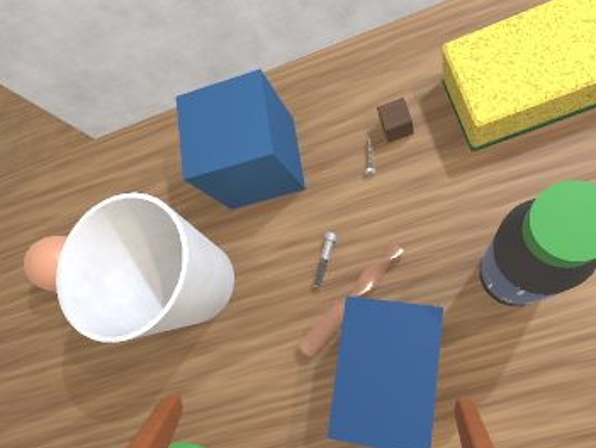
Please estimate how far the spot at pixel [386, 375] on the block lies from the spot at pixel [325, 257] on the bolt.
approximately 10.2 centimeters

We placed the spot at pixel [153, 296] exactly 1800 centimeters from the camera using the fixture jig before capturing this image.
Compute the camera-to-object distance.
1800 centimeters can't be right. It looks like about 31.1 centimeters.

